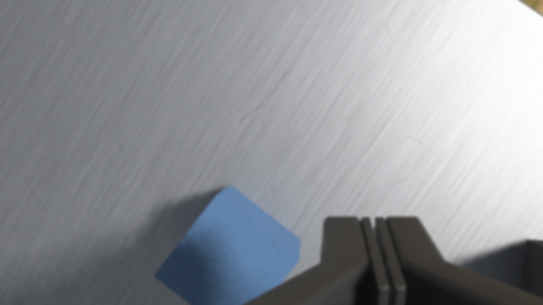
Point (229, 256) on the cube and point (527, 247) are 5.4 inches apart.
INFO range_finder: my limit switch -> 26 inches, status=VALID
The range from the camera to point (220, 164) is 10.2 inches.
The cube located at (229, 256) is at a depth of 8.6 inches.
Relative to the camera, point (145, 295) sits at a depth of 10.4 inches.
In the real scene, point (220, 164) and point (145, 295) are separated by 2.9 inches, point to point.
